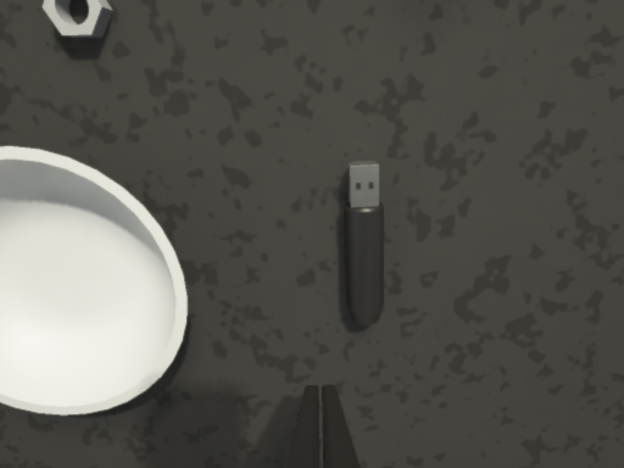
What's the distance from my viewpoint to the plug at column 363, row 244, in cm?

13

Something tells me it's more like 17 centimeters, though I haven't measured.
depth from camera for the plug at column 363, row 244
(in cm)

13

